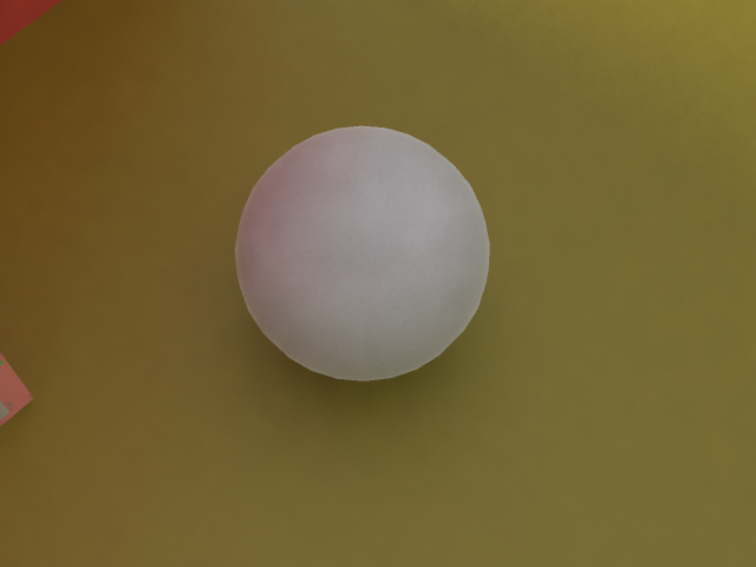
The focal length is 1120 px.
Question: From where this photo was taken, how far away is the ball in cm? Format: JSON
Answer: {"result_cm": 26.8}

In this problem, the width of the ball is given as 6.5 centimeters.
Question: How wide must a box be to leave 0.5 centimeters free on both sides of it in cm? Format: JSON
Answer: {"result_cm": 7.5}

